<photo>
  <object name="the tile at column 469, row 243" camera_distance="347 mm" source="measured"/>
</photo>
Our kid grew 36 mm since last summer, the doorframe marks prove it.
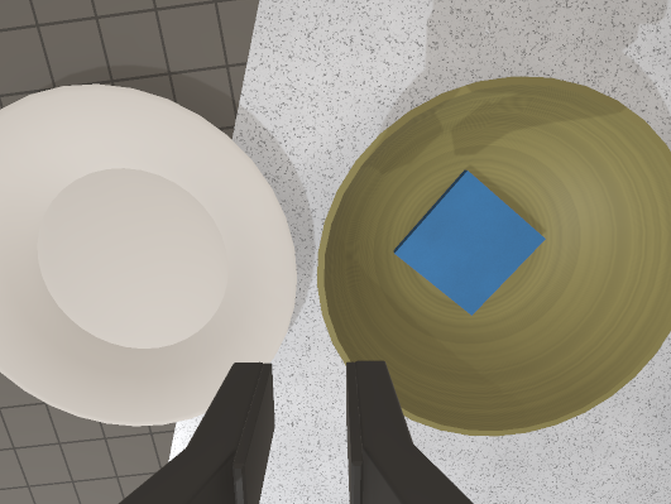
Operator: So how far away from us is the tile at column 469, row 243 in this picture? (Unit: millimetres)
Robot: 347 mm
